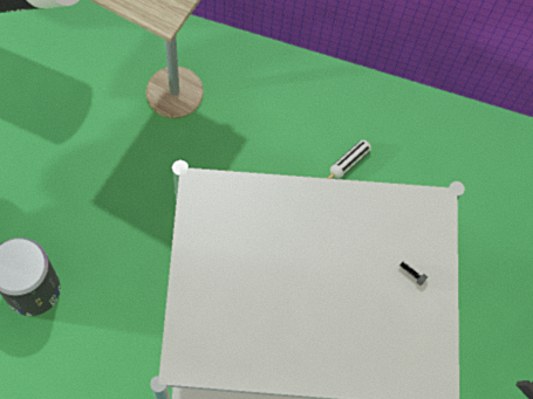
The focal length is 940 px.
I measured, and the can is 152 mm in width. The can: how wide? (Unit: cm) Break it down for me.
True span = 15.2 cm (given)
No estimate is needed, so the answer is 15.2 cm.
